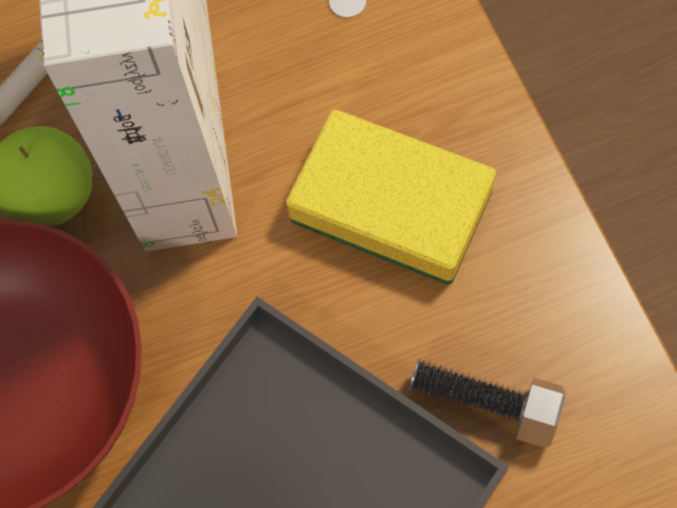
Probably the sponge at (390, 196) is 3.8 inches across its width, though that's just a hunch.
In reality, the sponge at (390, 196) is 2.8 inches wide.
